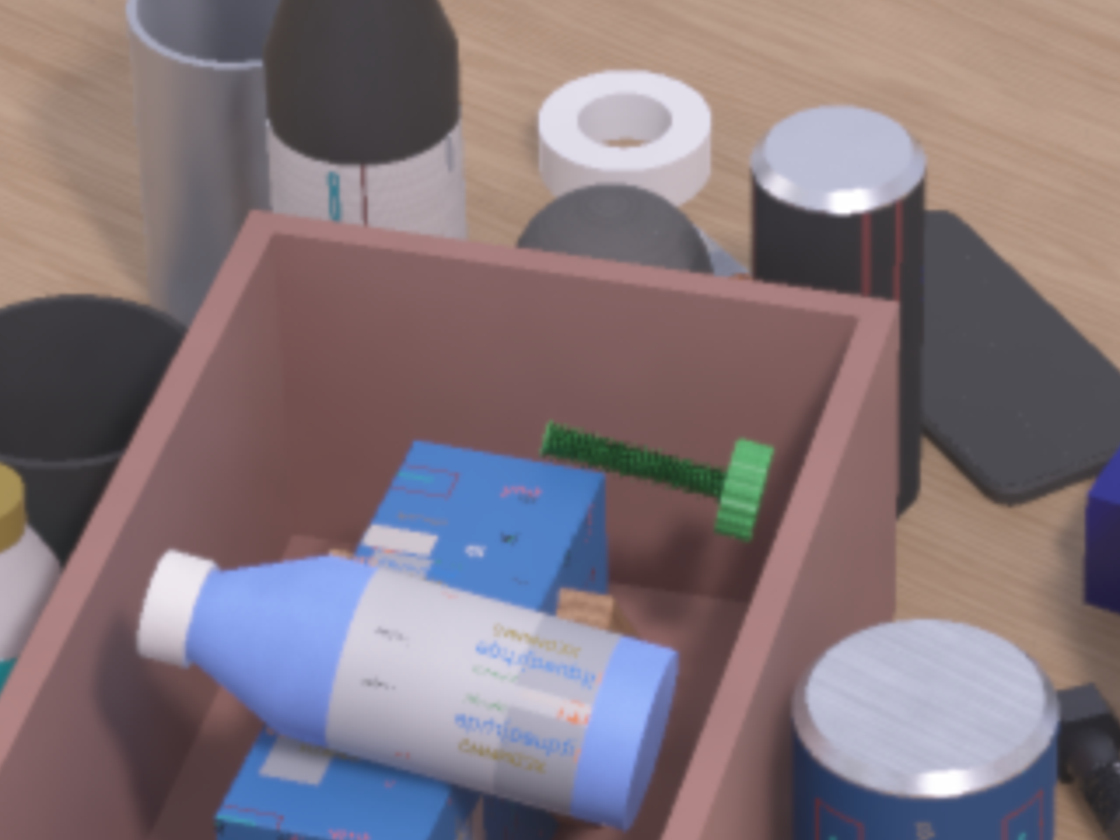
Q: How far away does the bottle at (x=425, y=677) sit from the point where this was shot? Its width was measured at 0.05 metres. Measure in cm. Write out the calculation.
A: Actual size = 5.0 cm (as stated)
Edge pixels: (378, 762), (428, 583)
Size in the image = √((428 − 378)² + (762 − 583)²) = 186 px
Focal length ≈ 6310 px
Distance = focal length × actual size ÷ size in the image = 6310 × 5.0 ÷ 186 = 169.6 cm
